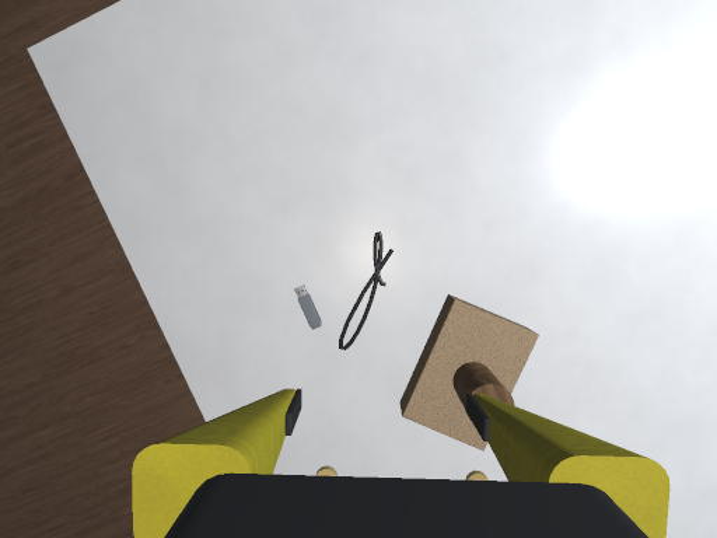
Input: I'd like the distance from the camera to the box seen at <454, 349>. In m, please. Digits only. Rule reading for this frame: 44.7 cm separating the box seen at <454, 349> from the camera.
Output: 0.447
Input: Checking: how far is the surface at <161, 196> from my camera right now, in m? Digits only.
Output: 0.489
